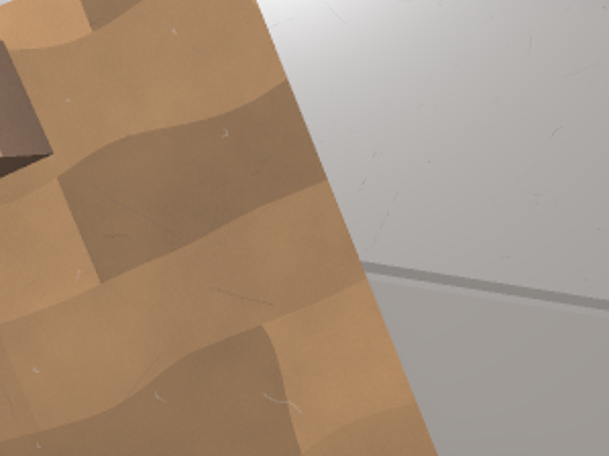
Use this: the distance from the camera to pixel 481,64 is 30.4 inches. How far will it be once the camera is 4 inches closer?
26.4 inches
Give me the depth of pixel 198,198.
roughly 7.5 inches
